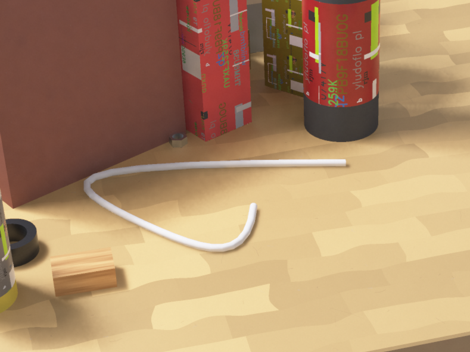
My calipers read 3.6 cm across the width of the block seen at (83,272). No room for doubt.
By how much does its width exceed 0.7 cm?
2.9 cm

